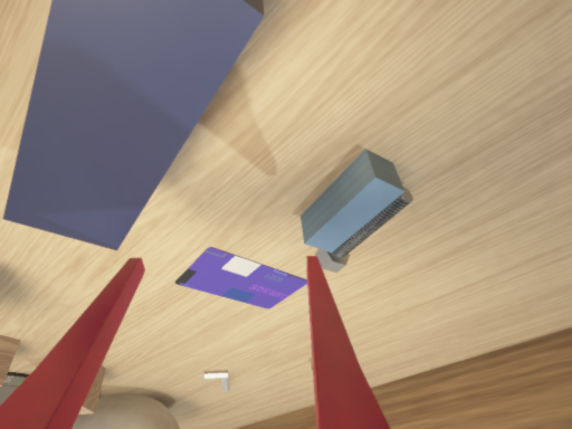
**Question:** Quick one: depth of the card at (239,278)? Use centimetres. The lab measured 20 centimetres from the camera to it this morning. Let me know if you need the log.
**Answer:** 20 cm

